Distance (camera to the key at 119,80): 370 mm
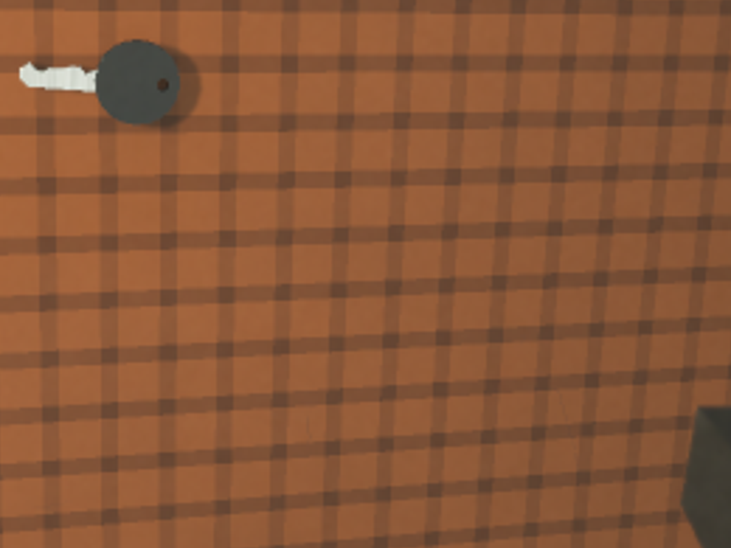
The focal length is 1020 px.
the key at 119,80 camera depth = 370 mm
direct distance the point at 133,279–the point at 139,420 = 60 mm
